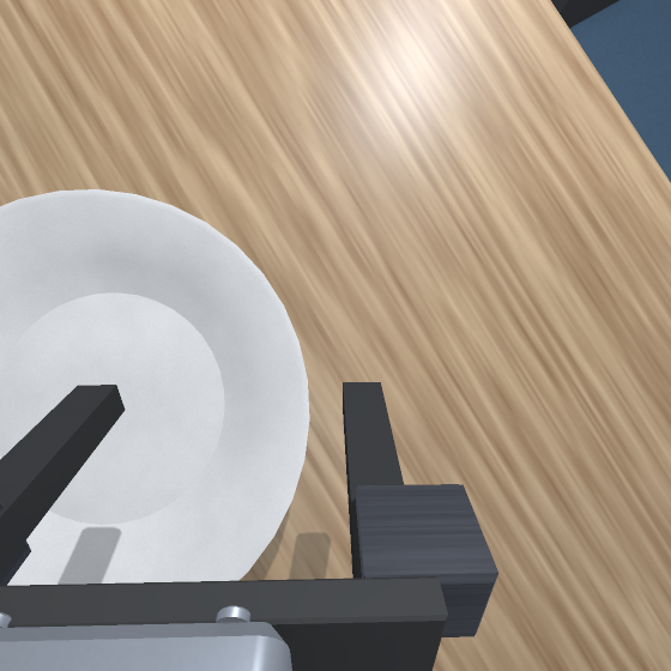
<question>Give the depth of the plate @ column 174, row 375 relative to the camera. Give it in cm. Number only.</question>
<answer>16.3</answer>
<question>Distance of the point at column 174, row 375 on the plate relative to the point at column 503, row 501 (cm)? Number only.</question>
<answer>16.1</answer>
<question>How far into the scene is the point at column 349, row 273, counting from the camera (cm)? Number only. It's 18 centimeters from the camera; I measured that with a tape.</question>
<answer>18</answer>
